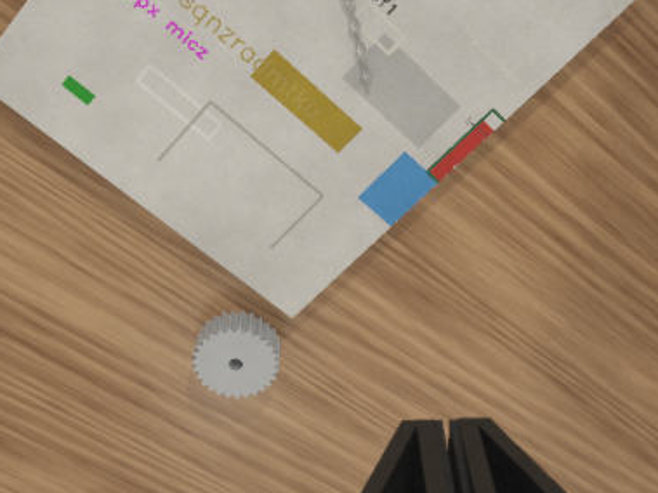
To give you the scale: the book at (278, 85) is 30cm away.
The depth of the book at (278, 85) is 30cm.
